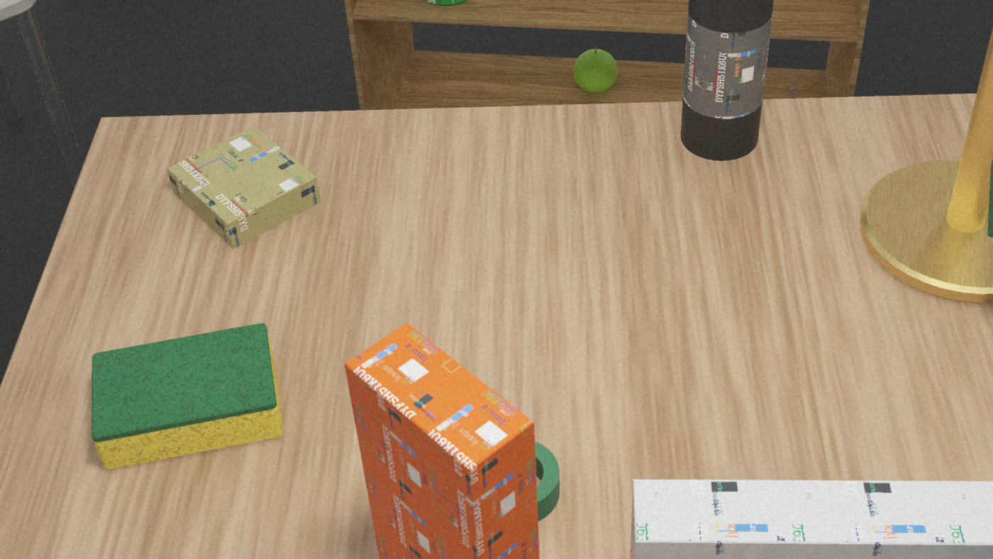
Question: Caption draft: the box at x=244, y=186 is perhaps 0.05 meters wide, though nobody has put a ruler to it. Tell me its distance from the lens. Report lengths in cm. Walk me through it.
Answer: Real span: about 8.3 cm
Edge pixels: (194, 211), (293, 158)
Span in pixels = sqrt((293 - 194)^2 + (211 - 158)^2) = 112 px
Focal length: about 1350 px
Distance from the camera = focal length * real span / span in pixels = 1350 * 8.3 / 112 = 100.0 cm
